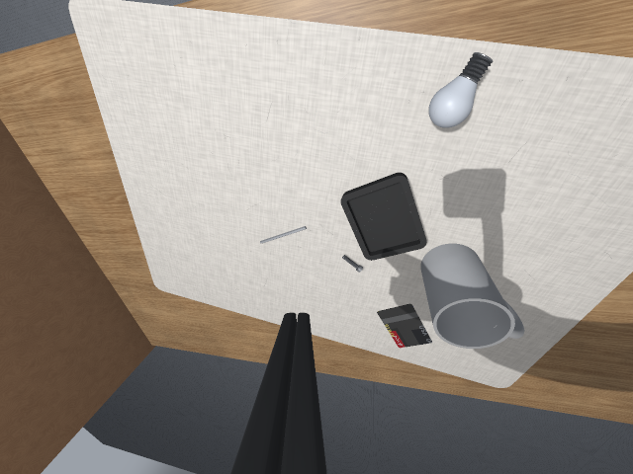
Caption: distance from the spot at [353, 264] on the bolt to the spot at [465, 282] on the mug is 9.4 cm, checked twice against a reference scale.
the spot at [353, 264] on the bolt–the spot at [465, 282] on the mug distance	9.4 cm
